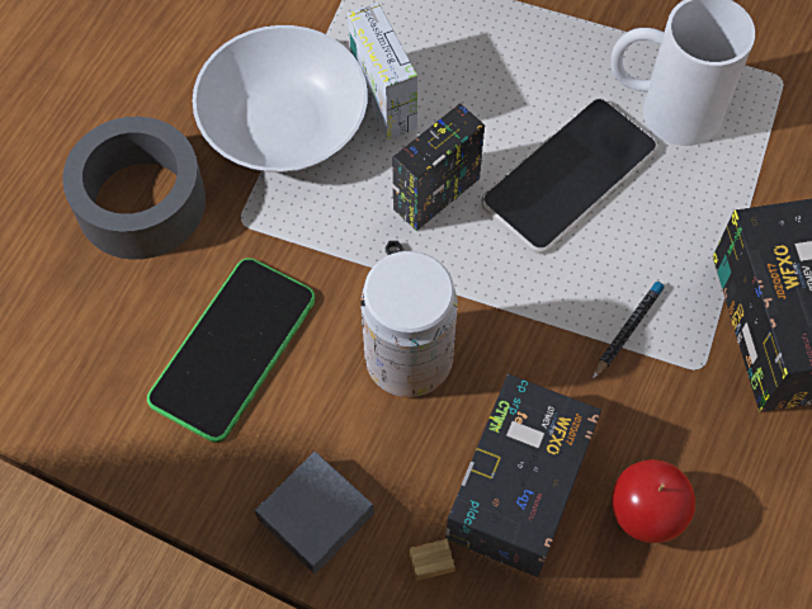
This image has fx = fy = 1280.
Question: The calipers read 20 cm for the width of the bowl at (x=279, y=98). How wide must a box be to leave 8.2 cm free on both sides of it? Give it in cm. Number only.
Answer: 36.4

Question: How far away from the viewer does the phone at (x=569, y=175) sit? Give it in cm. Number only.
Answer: 148.3

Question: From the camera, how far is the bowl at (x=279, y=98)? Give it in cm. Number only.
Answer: 153.6

